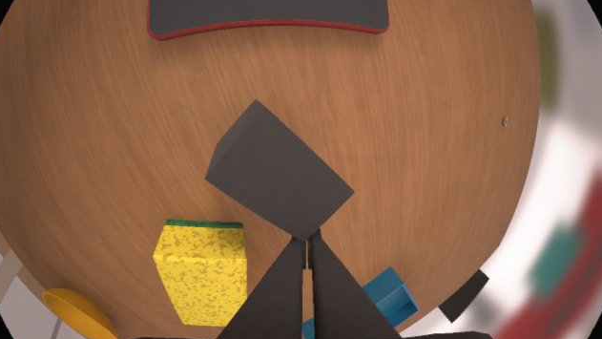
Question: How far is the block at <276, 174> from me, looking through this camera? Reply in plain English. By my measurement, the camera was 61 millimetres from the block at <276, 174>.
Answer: The camera is 61 millimetres from the block at <276, 174>.

